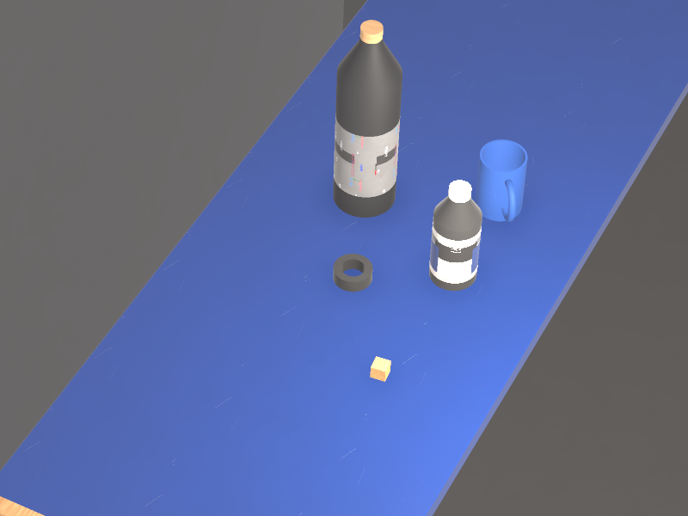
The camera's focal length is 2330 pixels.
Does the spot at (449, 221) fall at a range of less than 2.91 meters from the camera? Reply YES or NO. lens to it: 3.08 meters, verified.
NO

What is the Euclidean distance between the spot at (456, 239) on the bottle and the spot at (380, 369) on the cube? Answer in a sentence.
The segment joining the spot at (456, 239) on the bottle and the spot at (380, 369) on the cube has a length of 0.21 meters.

